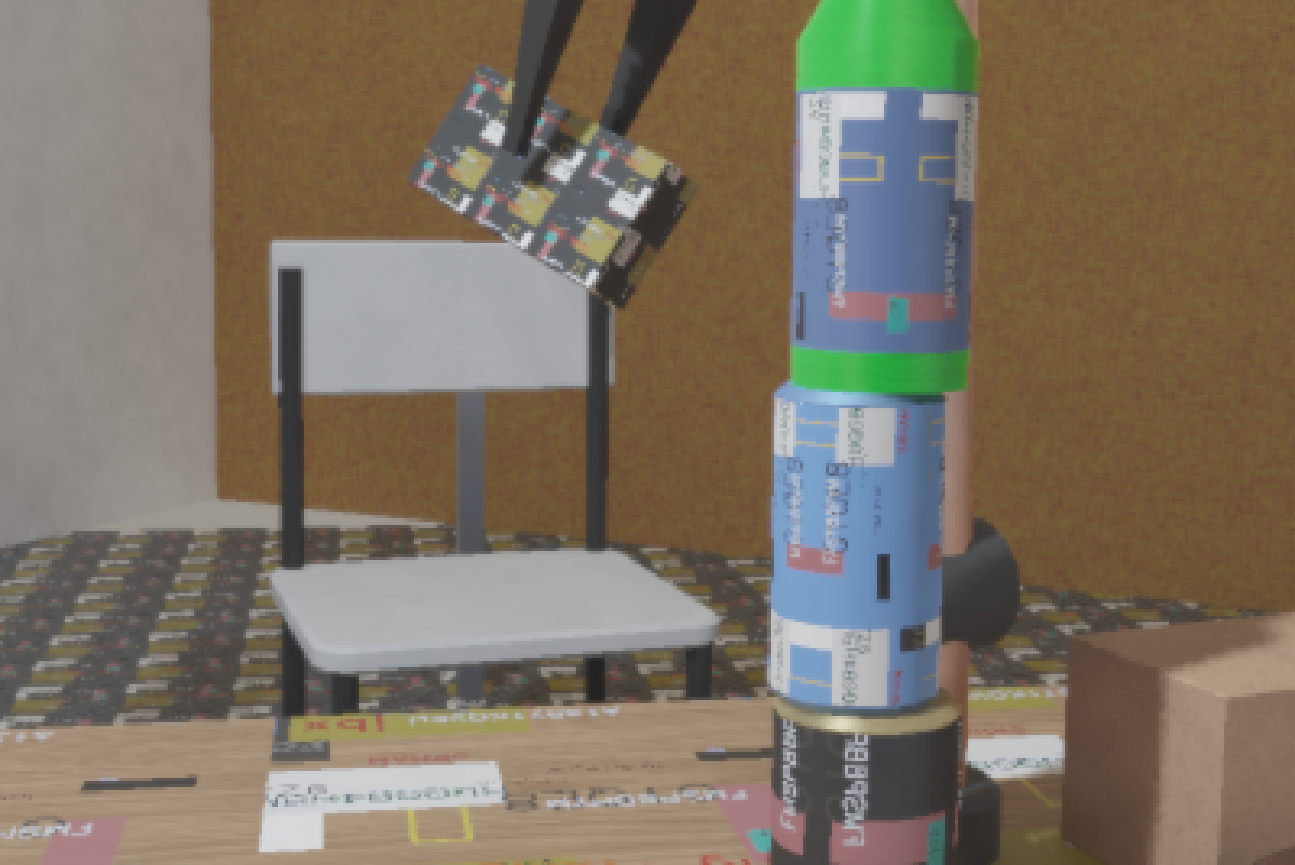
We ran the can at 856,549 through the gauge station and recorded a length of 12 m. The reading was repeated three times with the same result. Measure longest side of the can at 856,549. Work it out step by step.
12 m can't be right, so I'll go by the picture.
Depth ≈ 66.8 cm
Opposite edges: (851, 715), (861, 394)
Span in the image = √((861 - 851)² + (715 - 394)²) = 321 px
Focal length ≈ 1810 px
Physical span = depth · span in the image / focal length = 66.8 · 321 / 1810 = 11.8 cm
